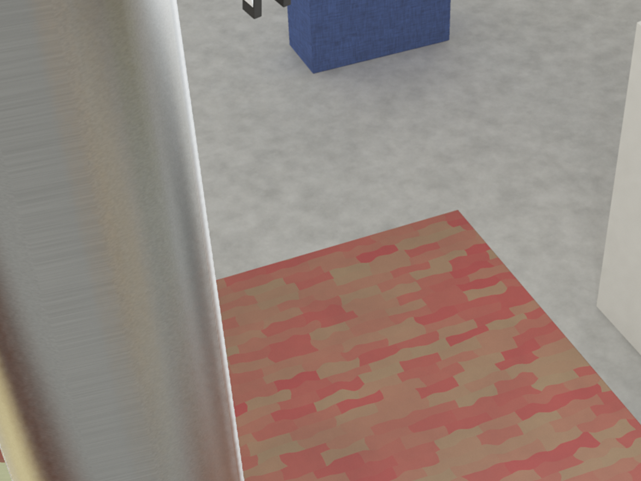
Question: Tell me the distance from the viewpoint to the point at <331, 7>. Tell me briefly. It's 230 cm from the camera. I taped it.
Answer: 230 cm.

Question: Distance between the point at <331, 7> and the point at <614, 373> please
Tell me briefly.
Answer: I get 95.9 cm.

